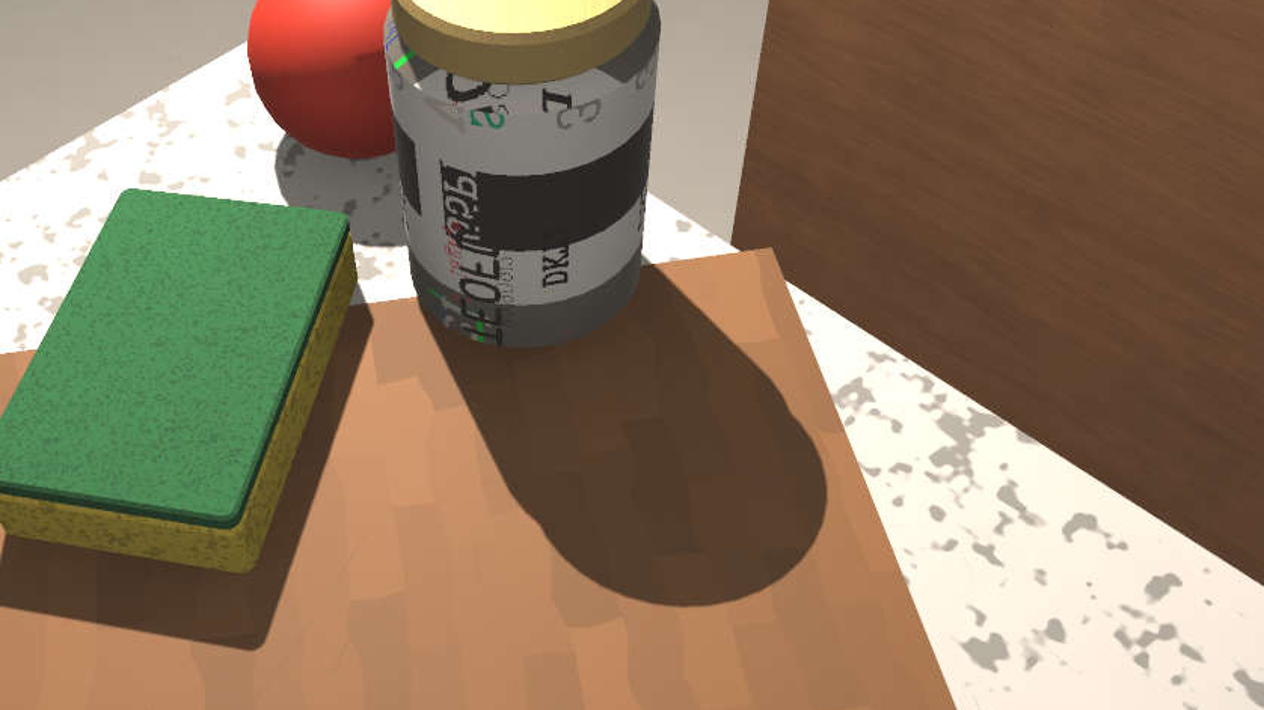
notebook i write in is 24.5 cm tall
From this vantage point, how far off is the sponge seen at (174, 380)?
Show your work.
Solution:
True span ~ 7.9 cm
Edges: (48, 327), (306, 420)
Apparent span = sqrt((306 - 48)**2 + (420 - 327)**2) = 274 px
Focal length ~ 1310 px
Depth = focal length * true span / apparent span = 1310 * 7.9 / 274 = 37.8 cm
